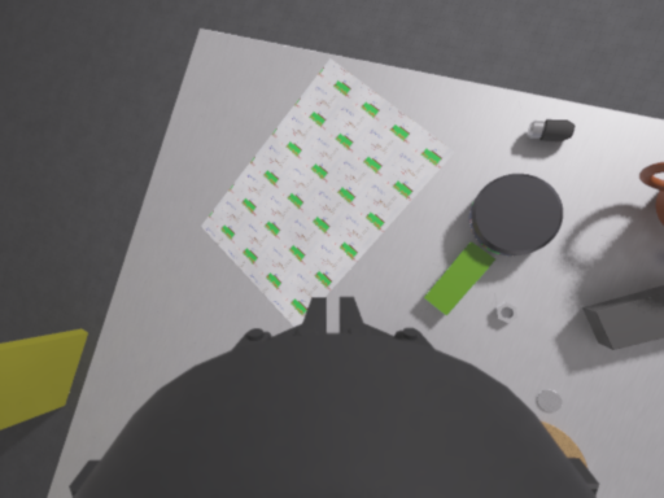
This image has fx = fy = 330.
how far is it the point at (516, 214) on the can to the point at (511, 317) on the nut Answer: ~11.1 cm
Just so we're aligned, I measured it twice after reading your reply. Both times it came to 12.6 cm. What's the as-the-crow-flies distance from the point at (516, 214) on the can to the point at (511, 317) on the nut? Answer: 12.6 cm
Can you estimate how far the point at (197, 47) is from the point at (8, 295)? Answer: ~231.5 cm
